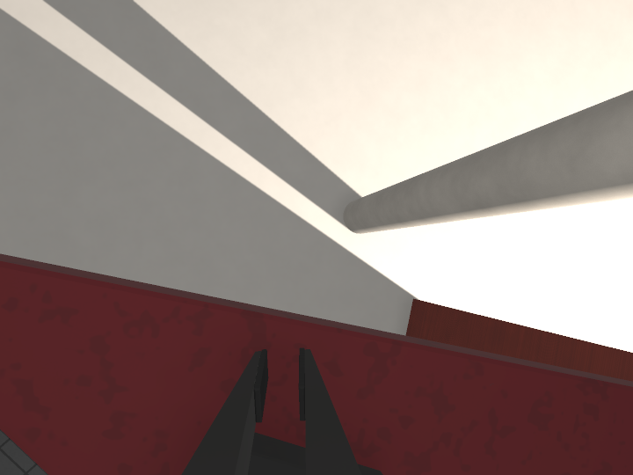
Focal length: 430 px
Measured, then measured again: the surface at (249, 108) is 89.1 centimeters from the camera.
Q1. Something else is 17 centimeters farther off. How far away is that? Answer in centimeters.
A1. 106.1 centimeters

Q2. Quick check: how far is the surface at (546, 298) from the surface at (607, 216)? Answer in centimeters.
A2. 26.9 centimeters

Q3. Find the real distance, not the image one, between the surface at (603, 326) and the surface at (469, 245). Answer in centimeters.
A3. 41.7 centimeters

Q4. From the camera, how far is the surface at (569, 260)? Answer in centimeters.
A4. 104.3 centimeters

